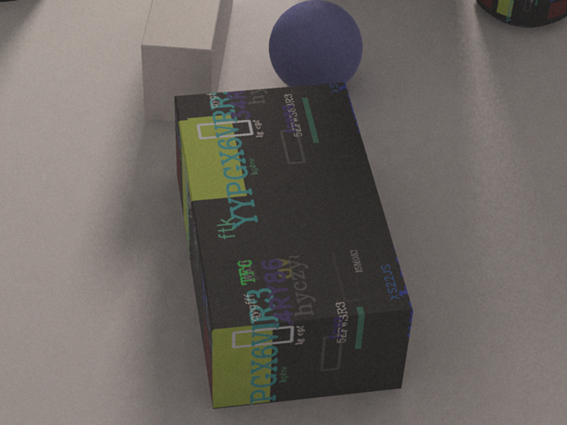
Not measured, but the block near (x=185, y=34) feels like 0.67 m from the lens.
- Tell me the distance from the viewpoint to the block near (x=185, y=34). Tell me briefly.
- Maybe 0.779 m.
